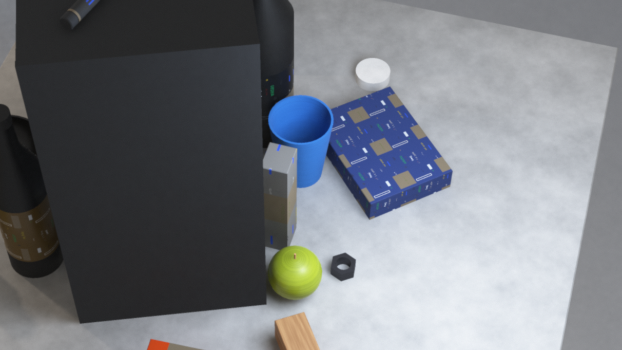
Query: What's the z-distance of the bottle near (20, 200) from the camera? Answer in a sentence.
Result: The distance between the lens and the bottle near (20, 200) is 1.59m.
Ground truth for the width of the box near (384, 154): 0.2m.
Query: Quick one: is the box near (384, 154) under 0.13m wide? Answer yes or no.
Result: No.
